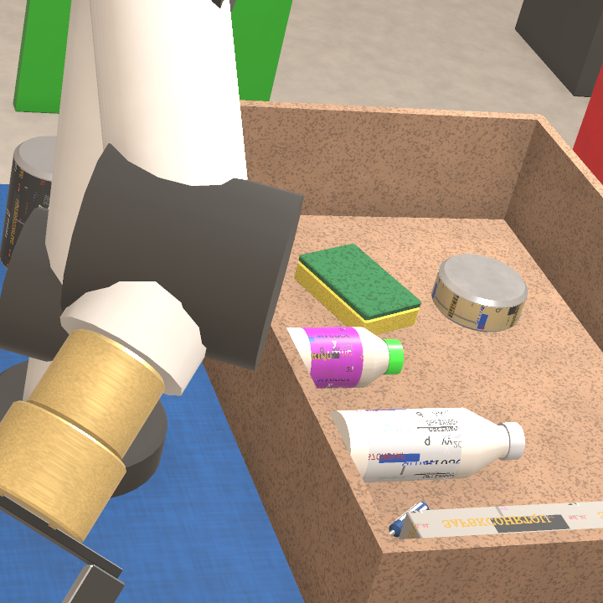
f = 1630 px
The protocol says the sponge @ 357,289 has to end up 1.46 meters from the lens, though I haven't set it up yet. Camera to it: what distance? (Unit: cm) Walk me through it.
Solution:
Actual size: about 10.9 cm
Edges: (312, 252), (400, 328)
Size in pixels = sqrt((400 - 312)^2 + (328 - 252)^2) = 116 px
Distance from the camera = focal length * actual size / size in pixels = 1630 * 10.9 / 116 = 153.2 cm
